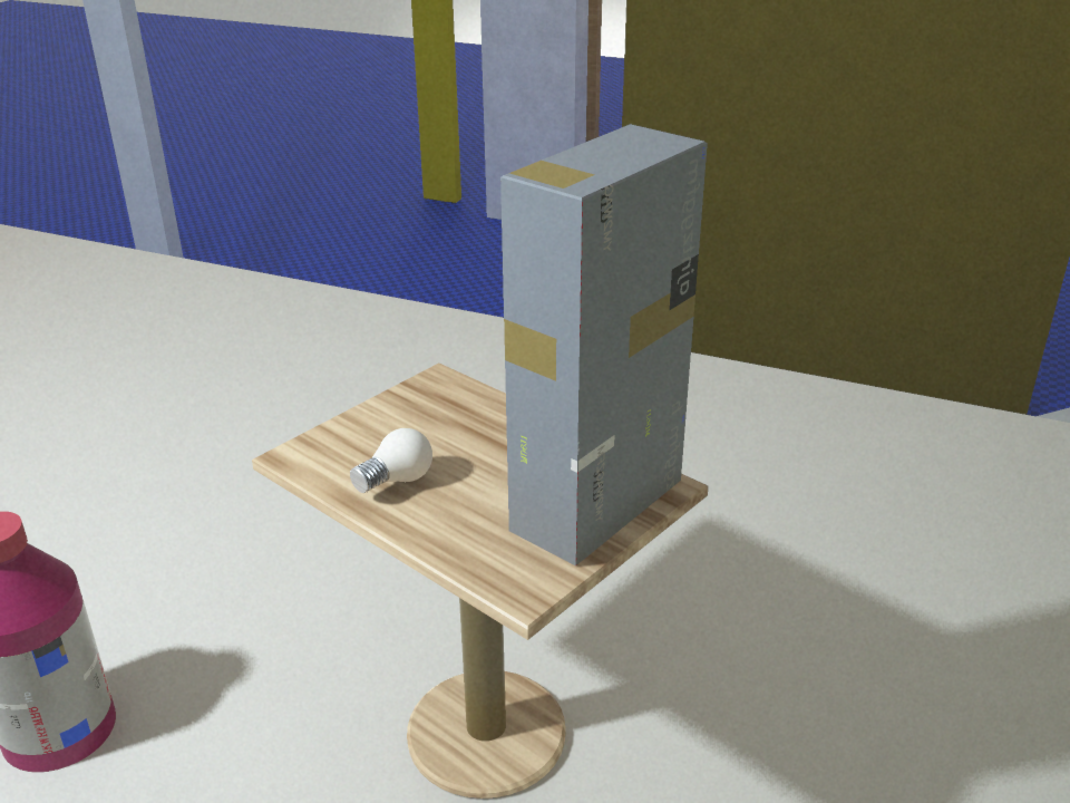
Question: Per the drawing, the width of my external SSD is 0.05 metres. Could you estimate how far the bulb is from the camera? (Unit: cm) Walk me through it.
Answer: Physical span ≈ 2.2 cm
Edge pixels: (377, 449), (408, 481)
Span in pixels = √((408 − 377)² + (481 − 449)²) = 45 px
Focal length ≈ 1080 px
Depth = focal length × physical span / span in pixels = 1080 × 2.2 / 45 = 52.8 cm
